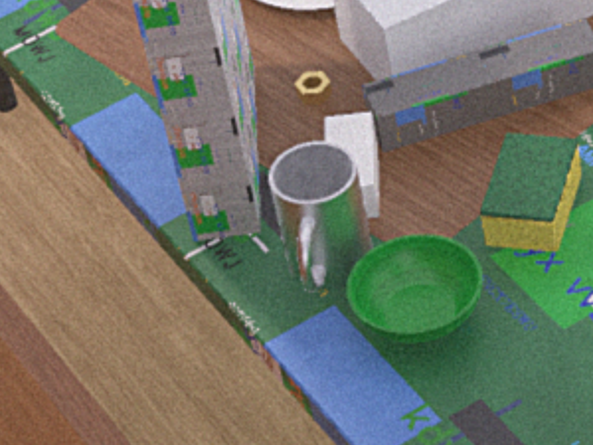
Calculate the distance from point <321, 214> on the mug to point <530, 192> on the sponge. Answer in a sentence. That's roughly 0.17 m.
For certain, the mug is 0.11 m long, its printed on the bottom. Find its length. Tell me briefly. 0.11 m end to end.
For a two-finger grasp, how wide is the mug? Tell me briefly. 0.06 m
